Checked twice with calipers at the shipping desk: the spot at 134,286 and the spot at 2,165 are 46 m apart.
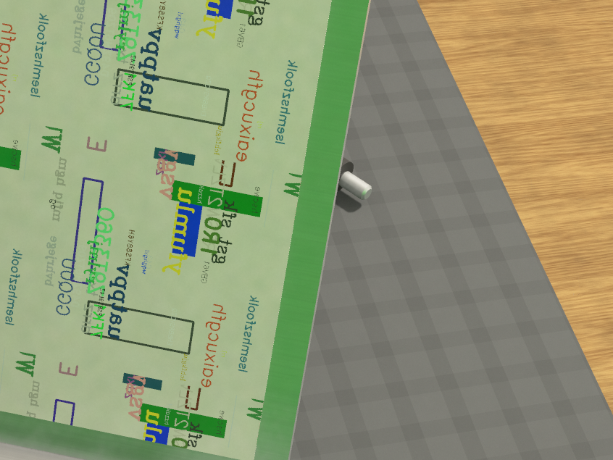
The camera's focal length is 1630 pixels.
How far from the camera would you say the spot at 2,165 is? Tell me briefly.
420 mm.
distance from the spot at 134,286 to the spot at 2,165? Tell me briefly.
That 46 m doesn't fit this picture. I'd estimate 46 mm.
